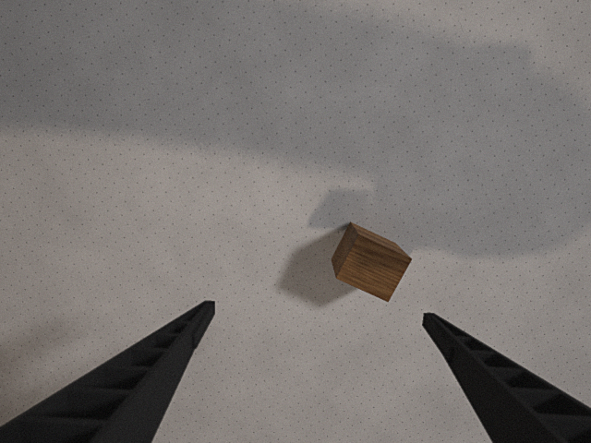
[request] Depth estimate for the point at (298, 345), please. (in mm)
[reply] 304
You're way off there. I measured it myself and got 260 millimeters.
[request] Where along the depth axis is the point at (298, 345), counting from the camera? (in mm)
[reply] 260
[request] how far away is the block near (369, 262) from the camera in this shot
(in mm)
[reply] 208
